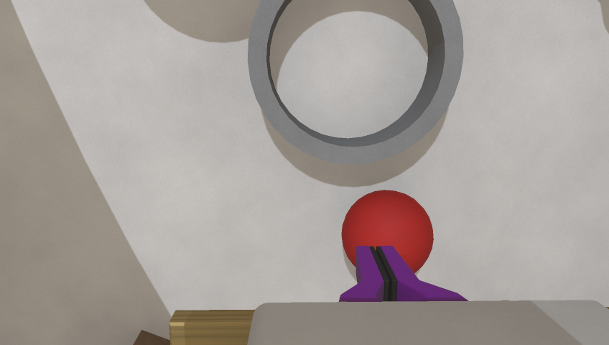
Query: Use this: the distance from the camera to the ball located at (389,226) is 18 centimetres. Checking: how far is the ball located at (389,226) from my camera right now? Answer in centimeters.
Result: 18 cm.
